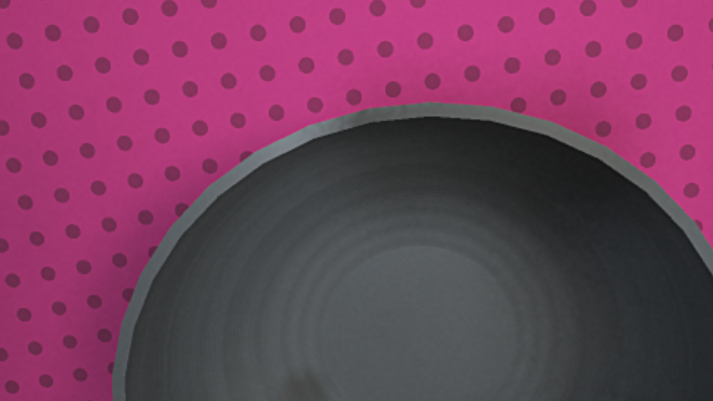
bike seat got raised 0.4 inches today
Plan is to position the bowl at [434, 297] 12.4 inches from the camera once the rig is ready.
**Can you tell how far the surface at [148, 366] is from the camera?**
5.8 inches

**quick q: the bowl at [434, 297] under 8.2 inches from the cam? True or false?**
true

